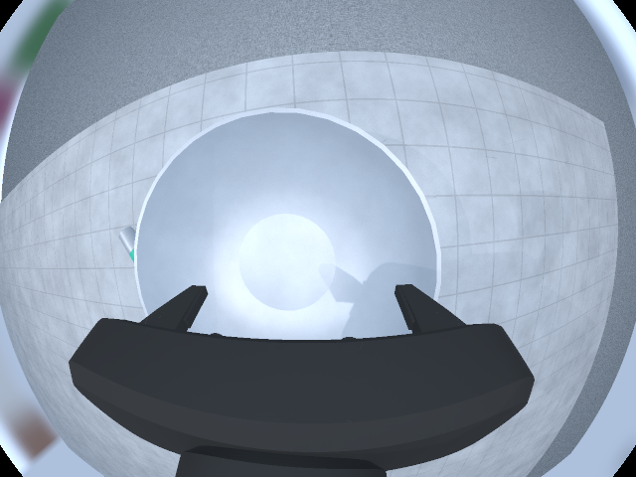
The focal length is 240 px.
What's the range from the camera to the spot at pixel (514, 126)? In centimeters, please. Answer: 17.2 cm
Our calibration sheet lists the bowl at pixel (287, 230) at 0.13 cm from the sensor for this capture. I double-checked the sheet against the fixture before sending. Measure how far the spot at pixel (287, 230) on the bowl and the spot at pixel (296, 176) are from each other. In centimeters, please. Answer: 4.2 cm
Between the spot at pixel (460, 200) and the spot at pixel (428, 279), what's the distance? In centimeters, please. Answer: 9.9 cm
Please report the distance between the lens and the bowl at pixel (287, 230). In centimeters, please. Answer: I think there's been a mix-up: it looks like 18.3 cm, not 0.13 cm.
